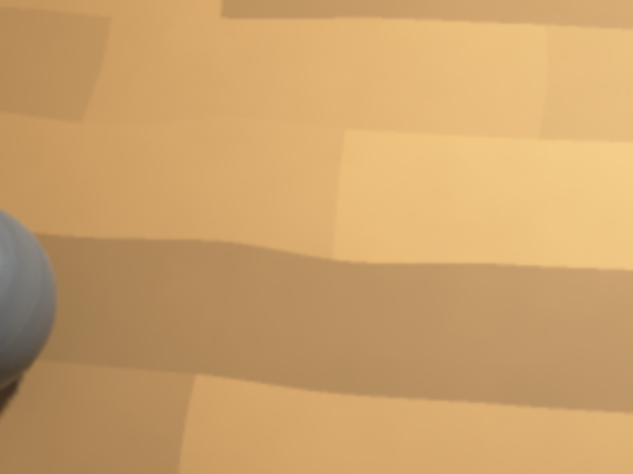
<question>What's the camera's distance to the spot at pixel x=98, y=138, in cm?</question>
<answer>39.7cm</answer>
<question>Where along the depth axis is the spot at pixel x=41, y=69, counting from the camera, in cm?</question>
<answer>41.5cm</answer>
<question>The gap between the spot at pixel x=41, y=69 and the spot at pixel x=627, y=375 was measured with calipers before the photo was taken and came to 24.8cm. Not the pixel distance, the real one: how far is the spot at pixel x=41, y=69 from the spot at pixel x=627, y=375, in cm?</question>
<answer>24.8cm</answer>
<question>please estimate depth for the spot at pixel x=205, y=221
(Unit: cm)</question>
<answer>36.7cm</answer>
